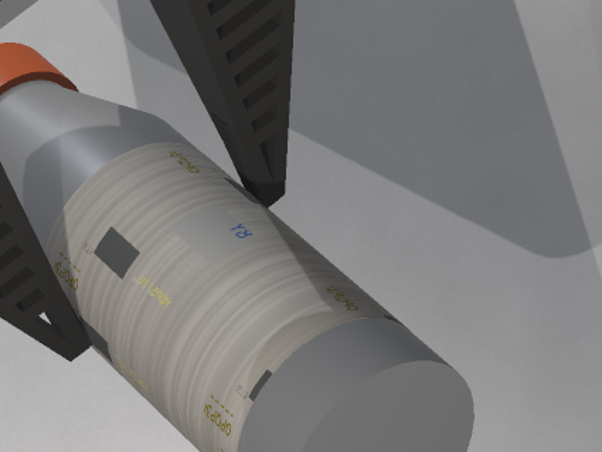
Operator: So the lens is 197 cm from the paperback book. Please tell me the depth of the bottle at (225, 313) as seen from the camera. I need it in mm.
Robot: I'd estimate 588 mm.
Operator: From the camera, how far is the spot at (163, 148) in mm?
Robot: 625 mm, roughly.
